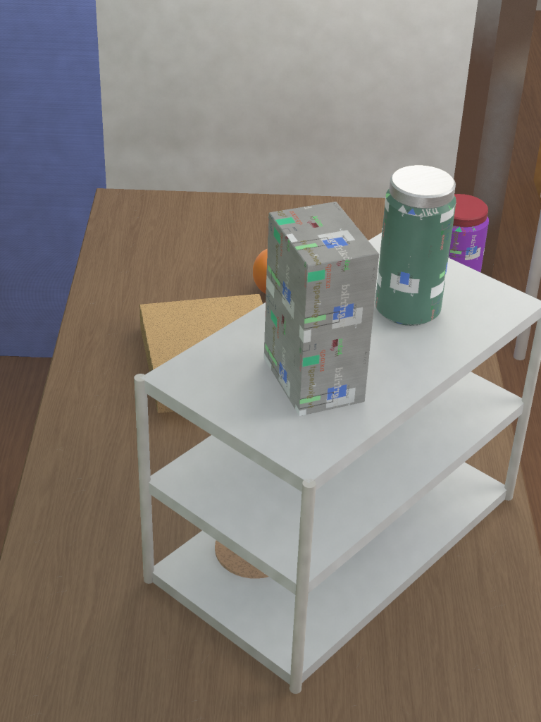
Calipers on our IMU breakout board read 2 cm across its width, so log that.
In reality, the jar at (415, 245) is 6.8 cm wide.
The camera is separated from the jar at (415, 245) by 119.7 cm.
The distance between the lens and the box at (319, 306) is 106.9 cm.
